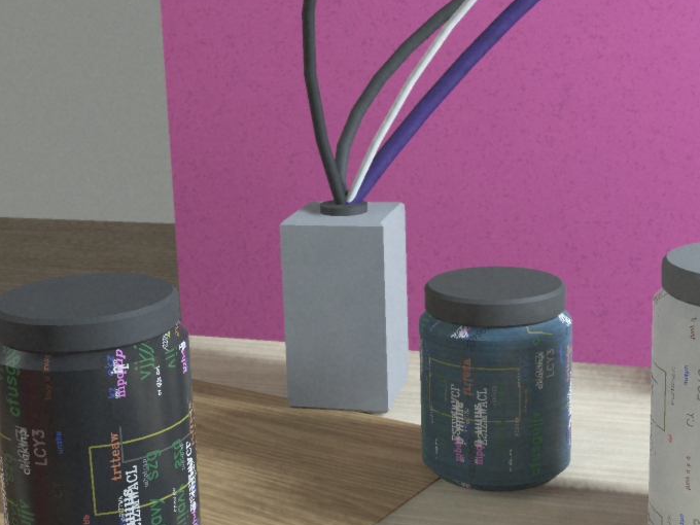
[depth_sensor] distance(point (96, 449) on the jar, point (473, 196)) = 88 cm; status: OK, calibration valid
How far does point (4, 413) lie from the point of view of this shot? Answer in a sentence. The z-distance from the camera to point (4, 413) is 66.7 cm.
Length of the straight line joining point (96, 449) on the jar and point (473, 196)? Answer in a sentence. The vector from point (96, 449) on the jar to point (473, 196) has a length of 88 cm.
